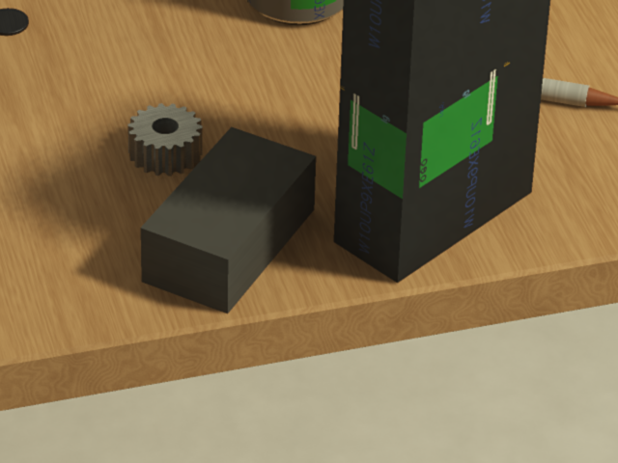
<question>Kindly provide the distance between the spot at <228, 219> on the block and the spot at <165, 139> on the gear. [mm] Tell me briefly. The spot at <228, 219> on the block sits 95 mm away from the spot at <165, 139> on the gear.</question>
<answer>I get 95 mm.</answer>
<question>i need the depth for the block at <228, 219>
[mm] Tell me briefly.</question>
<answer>It's 1418 mm away.</answer>
